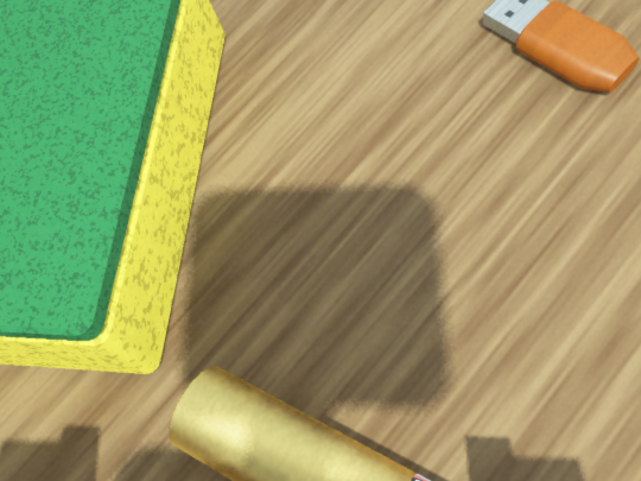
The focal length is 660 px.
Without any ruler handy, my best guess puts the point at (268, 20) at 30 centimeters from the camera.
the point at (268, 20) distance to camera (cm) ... 19
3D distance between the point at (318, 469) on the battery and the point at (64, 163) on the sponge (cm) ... 8
